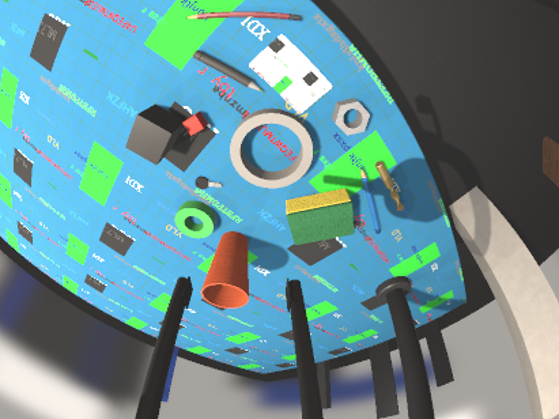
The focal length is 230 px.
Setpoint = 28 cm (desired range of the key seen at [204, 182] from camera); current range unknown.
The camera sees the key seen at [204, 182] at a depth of 32.4 cm.
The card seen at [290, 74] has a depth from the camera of 23.9 cm.
